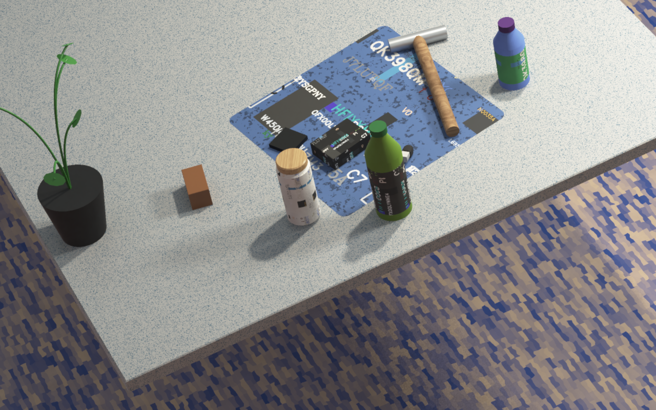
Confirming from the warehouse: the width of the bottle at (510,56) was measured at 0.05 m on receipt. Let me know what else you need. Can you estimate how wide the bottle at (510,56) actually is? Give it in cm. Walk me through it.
Real span: about 5.0 cm (from the question)
There's nothing to calculate: the width is 5.0 cm.
